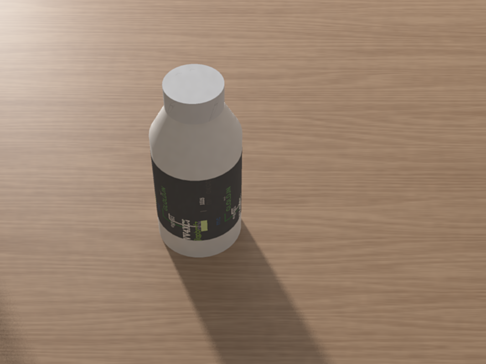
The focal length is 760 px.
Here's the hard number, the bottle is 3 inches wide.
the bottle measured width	3 inches
